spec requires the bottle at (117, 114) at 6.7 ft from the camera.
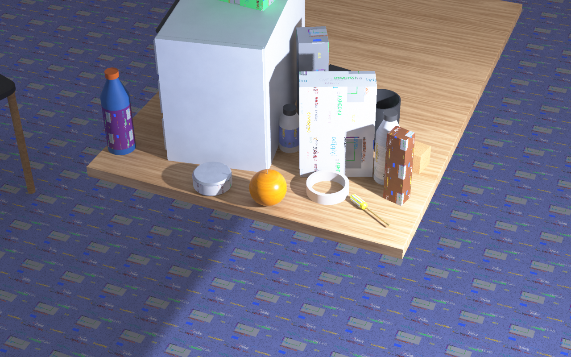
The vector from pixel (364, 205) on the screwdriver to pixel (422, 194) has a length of 0.5 ft.
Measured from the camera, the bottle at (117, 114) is 7.2 ft away.
